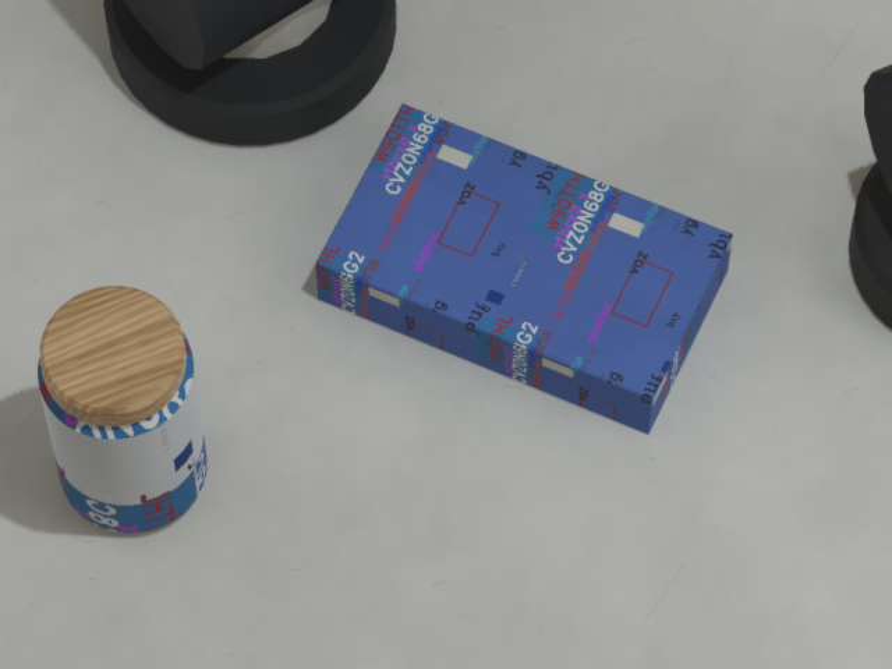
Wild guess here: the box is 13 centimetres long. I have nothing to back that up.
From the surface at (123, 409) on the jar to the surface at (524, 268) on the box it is 22 centimetres.
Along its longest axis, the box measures 17 centimetres.
